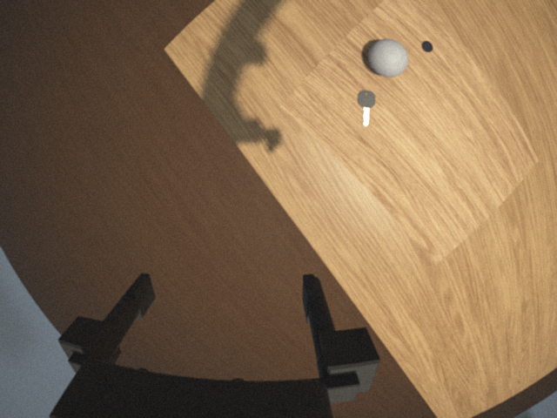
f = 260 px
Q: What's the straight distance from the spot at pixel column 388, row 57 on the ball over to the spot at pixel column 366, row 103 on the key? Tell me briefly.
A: 3.3 inches
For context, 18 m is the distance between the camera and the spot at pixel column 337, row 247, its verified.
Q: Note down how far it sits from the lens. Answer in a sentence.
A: It looks closer to 17.5 inches, so I'd double-check that 18 m.
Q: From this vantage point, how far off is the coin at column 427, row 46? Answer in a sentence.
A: That's 11.8 inches.
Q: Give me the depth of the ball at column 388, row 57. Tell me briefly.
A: Approximately 10.9 inches.
